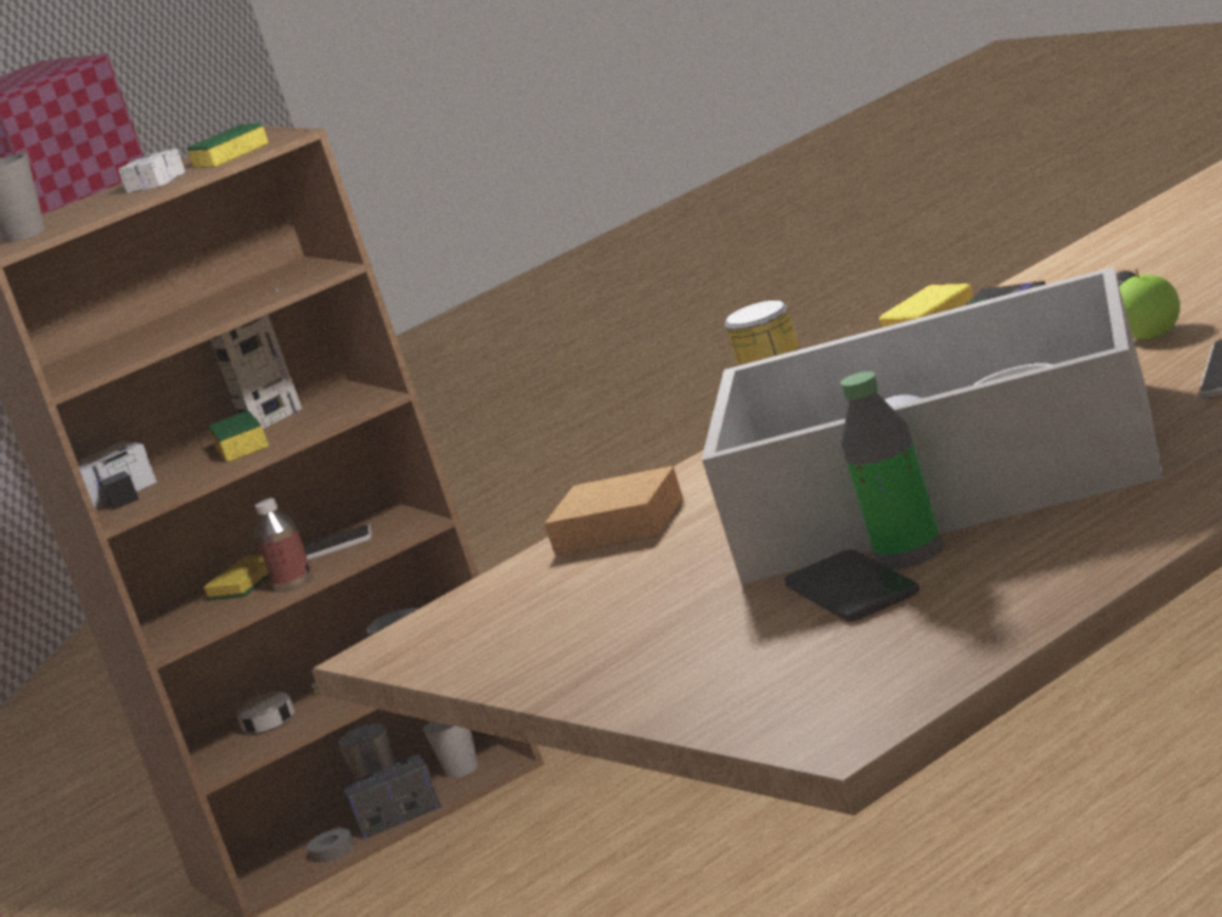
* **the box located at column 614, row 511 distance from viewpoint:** 2.81 m
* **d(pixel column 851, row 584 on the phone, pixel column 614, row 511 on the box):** 0.37 m
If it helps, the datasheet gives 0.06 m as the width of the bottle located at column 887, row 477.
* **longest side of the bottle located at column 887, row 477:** 0.18 m
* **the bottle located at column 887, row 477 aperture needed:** 0.06 m
